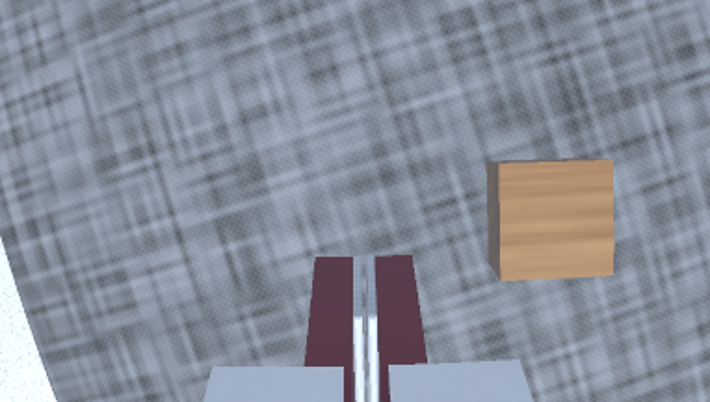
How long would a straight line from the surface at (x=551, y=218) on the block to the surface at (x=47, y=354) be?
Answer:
roughly 13 cm
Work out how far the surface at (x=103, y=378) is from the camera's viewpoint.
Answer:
17.9 cm or so.
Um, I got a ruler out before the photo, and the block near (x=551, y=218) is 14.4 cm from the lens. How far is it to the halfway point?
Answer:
That comes to 7.2 cm.
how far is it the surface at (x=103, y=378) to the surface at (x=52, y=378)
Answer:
1.5 cm
